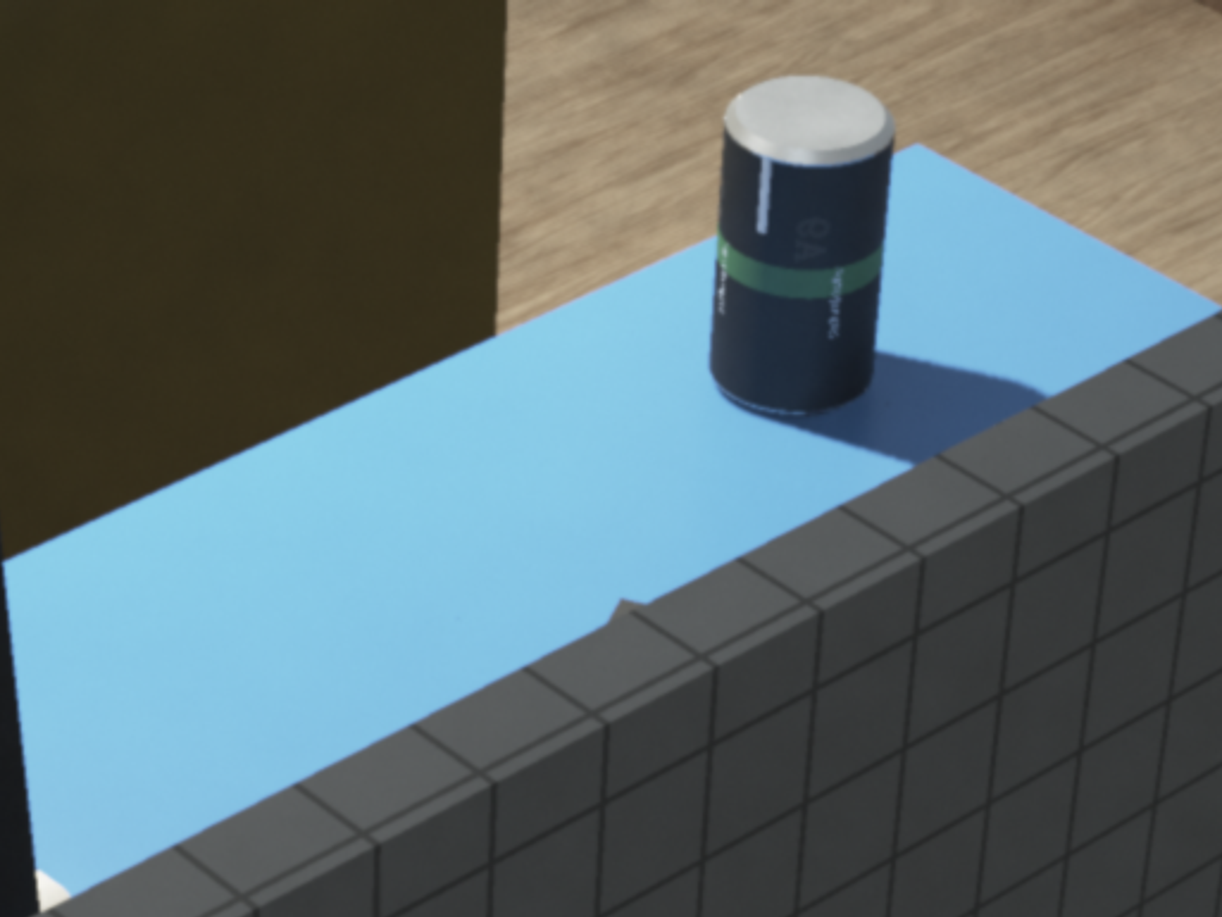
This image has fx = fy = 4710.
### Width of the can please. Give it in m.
0.06 metres

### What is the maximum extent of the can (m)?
0.13 metres

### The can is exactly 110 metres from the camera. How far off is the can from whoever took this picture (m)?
About 1.82 metres, going by the photo. Is 110 metres a typo?

